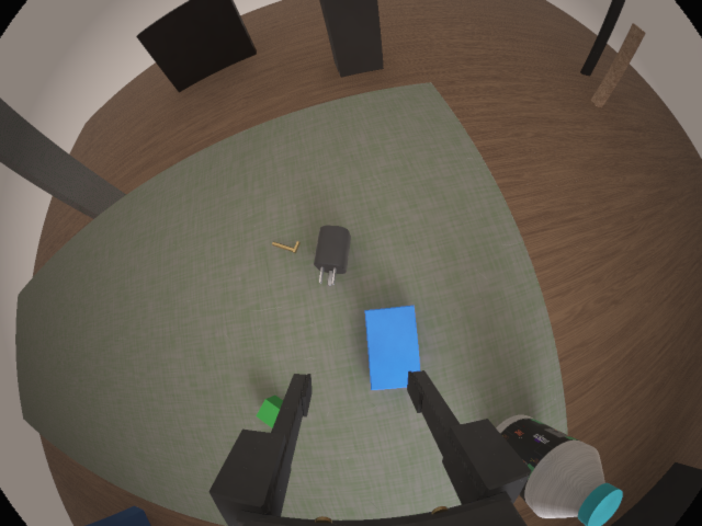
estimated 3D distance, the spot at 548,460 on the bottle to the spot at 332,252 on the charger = 25.6 cm
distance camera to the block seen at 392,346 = 22.3 cm
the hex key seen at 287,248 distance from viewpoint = 28.6 cm
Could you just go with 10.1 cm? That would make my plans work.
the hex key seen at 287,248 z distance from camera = 28.6 cm
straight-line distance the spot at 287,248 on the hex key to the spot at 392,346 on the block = 15.6 cm
